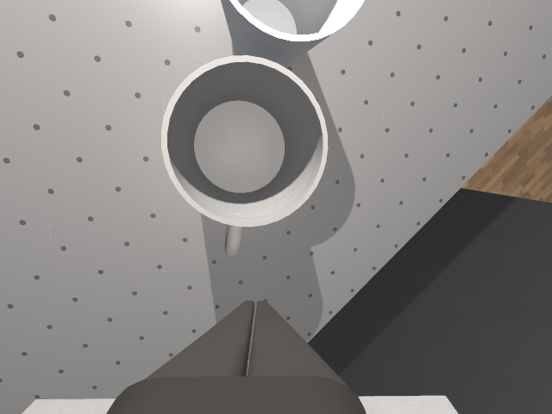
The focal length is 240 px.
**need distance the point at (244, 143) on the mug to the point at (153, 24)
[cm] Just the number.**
11.9

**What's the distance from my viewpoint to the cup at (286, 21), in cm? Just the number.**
21.4

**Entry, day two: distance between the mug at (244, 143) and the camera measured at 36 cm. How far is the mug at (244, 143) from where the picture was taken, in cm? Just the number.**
36

